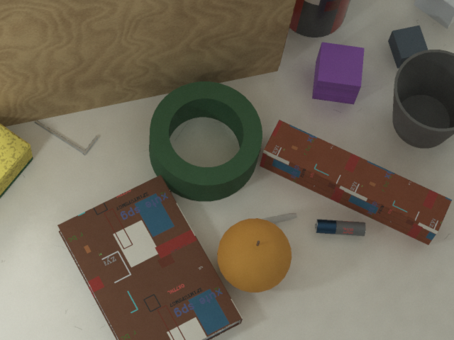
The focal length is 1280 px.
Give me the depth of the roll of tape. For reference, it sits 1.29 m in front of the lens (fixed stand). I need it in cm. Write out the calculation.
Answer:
Distance ≈ 129.0 cm (given)
So the depth is 129.0 cm.
